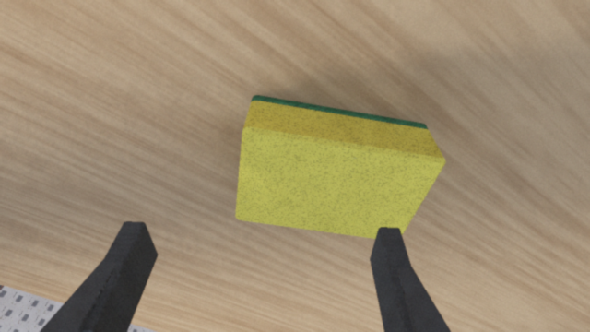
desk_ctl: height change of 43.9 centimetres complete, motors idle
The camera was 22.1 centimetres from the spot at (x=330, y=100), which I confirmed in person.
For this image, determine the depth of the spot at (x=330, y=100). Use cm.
22.1 centimeters
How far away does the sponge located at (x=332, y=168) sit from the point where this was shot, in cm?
~20.1 centimeters
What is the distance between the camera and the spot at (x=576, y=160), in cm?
~24.7 centimeters
